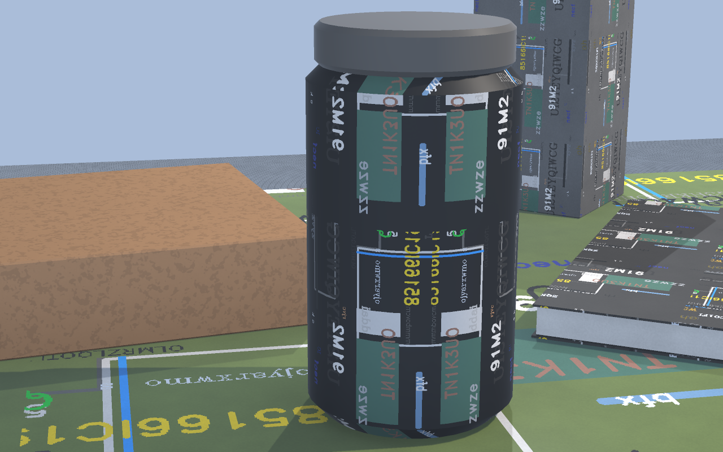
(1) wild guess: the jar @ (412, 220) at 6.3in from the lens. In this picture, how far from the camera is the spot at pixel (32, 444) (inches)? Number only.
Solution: 17.1
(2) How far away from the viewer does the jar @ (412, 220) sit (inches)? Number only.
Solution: 16.3
